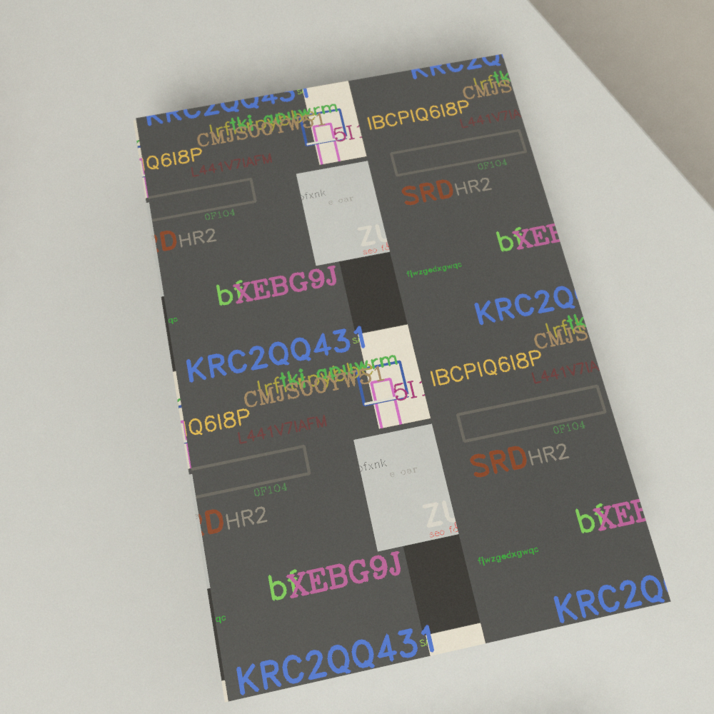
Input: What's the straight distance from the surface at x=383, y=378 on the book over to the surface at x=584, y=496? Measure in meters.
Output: about 0.064 metres
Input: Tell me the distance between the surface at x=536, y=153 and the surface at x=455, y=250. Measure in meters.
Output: about 0.072 metres
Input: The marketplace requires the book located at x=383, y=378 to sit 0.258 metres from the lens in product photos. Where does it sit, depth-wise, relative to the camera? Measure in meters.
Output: about 0.255 metres
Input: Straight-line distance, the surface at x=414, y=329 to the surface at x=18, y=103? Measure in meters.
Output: about 0.17 metres
